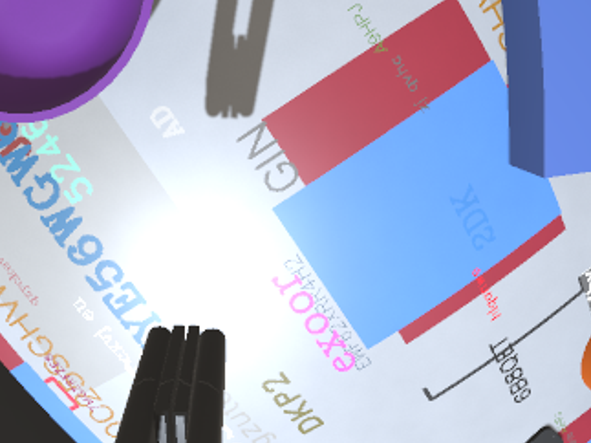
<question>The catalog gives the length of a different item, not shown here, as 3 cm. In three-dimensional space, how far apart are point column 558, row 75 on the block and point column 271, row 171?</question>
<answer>11.1 cm</answer>
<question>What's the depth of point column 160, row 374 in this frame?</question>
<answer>8.3 cm</answer>
